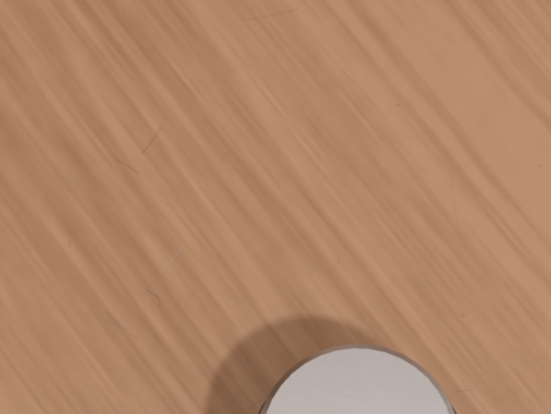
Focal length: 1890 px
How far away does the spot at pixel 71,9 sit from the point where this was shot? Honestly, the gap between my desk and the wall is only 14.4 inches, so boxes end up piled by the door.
Roughly 29.6 inches
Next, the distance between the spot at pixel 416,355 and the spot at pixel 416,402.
Roughly 4.3 inches
